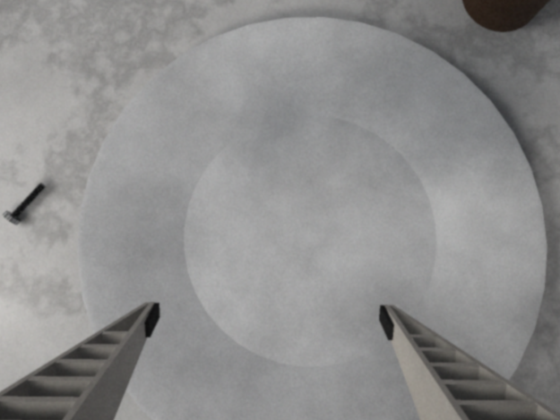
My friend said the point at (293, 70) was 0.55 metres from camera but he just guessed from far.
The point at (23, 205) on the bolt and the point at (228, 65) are 0.136 metres apart.
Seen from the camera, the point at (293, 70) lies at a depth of 0.267 metres.
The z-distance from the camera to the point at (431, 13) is 0.287 metres.
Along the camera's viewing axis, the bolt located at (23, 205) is 0.26 metres out.
